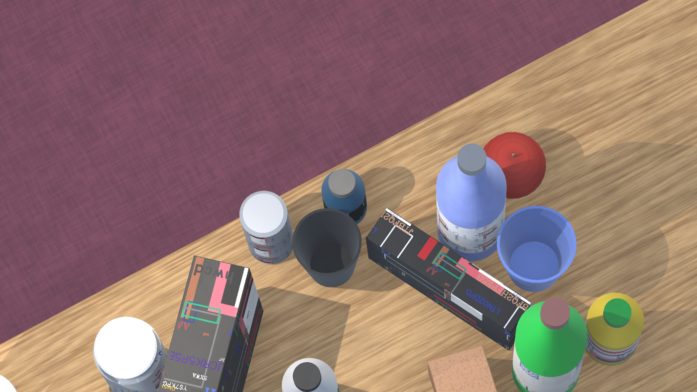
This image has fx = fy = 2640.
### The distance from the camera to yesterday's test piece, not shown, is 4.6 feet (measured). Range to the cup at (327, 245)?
9.9 feet

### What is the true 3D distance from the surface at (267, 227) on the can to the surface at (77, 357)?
0.9 feet

